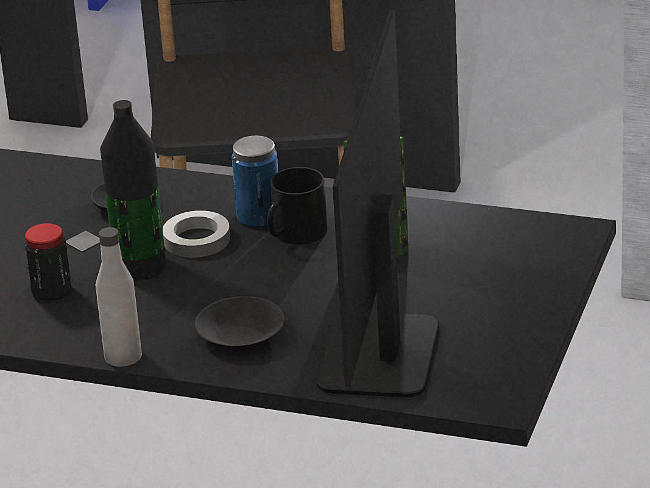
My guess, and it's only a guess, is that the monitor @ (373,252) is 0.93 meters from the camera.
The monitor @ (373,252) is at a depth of 3.73 meters.
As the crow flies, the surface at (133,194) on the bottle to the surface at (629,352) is 1.58 meters.
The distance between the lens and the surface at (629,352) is 5.21 meters.
